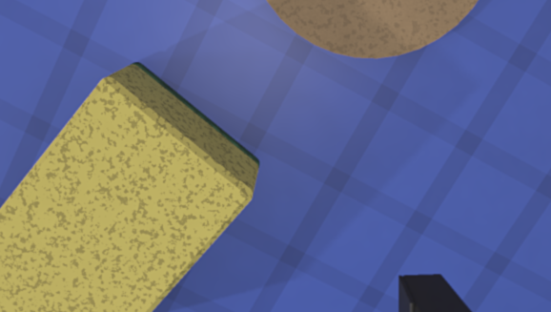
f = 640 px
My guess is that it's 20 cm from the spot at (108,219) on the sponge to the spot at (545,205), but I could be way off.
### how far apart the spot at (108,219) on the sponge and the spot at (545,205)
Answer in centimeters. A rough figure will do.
17

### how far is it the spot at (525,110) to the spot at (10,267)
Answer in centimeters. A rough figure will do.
20

